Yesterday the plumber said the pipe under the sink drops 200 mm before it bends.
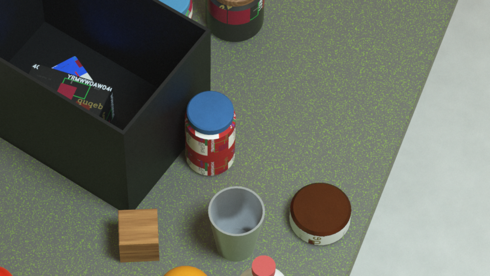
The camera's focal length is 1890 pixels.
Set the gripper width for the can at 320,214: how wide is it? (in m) 0.08
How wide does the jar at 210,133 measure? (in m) 0.07
